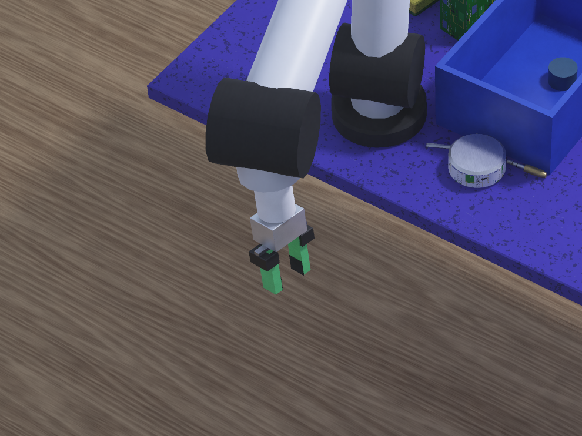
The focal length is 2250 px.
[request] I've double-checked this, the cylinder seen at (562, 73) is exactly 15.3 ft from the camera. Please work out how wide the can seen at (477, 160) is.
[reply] 0.4 ft
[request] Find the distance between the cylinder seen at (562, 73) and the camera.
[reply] 15.3 ft
